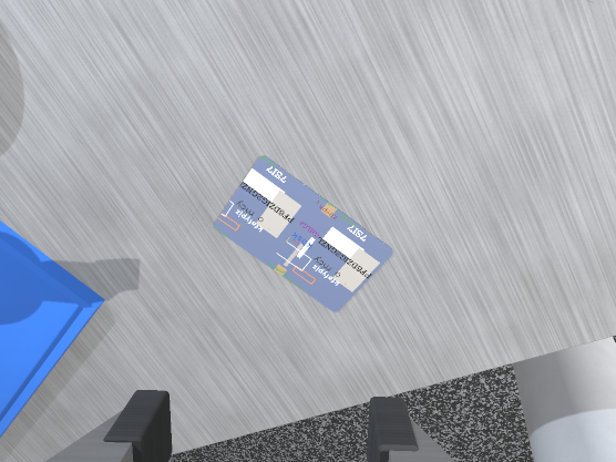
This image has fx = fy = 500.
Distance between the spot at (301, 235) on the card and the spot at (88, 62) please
13.9 cm
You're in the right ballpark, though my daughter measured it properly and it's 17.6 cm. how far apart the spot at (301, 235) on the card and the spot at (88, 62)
17.6 cm
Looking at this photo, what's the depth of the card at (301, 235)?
34.2 cm
